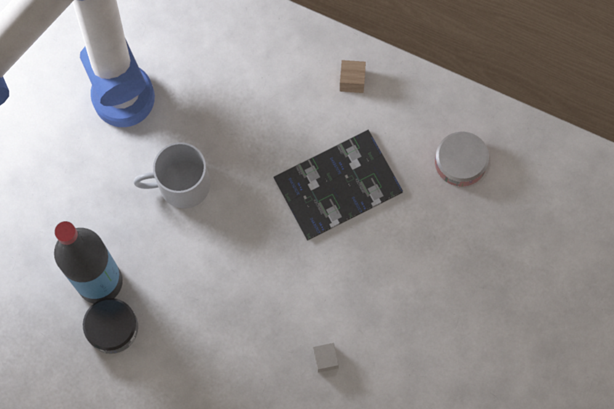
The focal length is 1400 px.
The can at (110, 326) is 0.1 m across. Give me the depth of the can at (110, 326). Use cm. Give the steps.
True size = 10.0 cm, as given
Edges: (91, 306), (130, 345)
Apparent size = sqrt((130 - 91)^2 + (345 - 306)^2) = 55 px
Distance from the camera = focal length * true size / apparent size = 1400 * 10.0 / 55 = 254.5 cm
